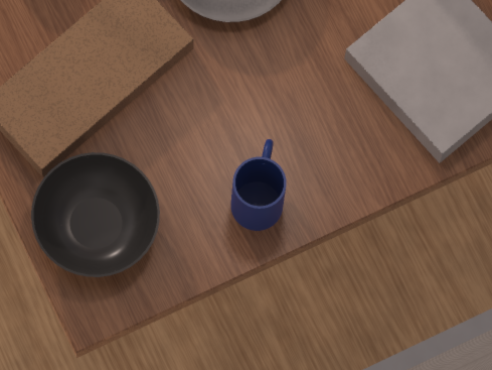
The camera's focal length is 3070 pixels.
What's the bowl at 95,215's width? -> Looks like 16 cm.
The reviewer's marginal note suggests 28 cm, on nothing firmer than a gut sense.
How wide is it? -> Around 16 cm, I'd say.
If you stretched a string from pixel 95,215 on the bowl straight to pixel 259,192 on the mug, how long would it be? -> The distance is about 21 cm.
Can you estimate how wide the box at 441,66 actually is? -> I'd estimate 17 cm.
